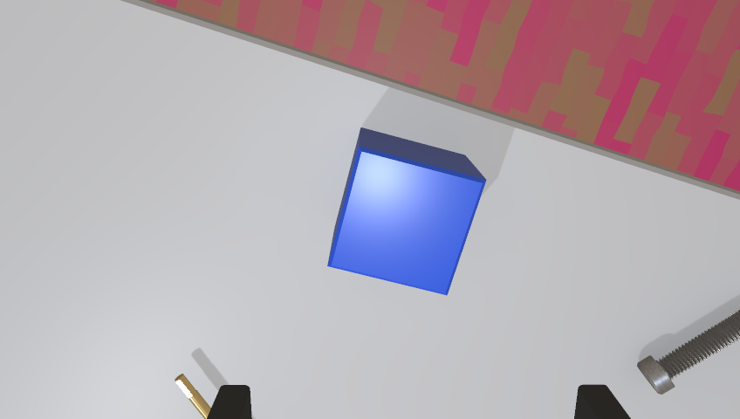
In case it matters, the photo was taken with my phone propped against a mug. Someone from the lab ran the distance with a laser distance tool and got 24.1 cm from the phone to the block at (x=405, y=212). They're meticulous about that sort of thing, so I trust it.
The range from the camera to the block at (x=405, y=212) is 24.1 cm.
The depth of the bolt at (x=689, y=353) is 31.4 cm.
